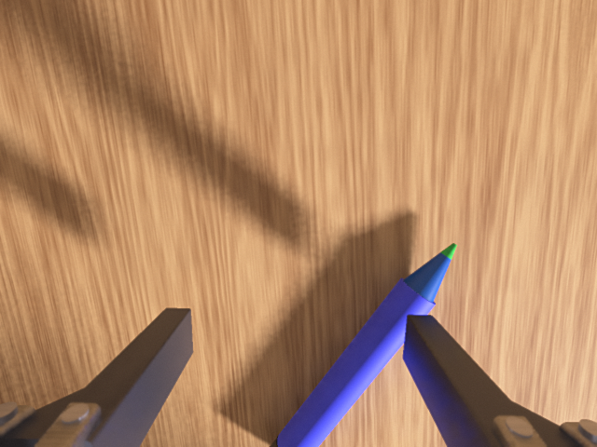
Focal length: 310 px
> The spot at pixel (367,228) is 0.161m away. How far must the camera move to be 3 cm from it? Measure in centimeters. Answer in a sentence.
That comes to 13.1 cm.
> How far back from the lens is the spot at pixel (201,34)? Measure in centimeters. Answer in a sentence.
The spot at pixel (201,34) sits 14.5 cm from the camera.
